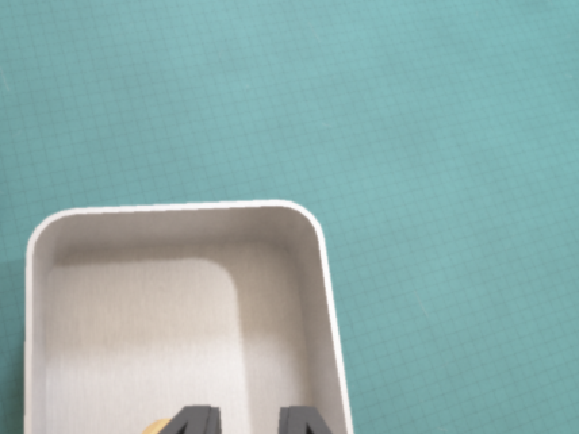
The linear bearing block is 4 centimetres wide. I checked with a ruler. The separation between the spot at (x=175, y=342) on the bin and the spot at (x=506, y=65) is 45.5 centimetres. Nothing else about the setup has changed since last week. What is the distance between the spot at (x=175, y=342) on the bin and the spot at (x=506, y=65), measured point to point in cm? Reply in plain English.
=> Between the spot at (x=175, y=342) on the bin and the spot at (x=506, y=65), the distance is 45.5 centimetres.
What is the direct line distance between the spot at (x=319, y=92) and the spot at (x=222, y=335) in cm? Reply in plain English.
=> A string stretched from the spot at (x=319, y=92) to the spot at (x=222, y=335) would measure 25.8 centimetres.
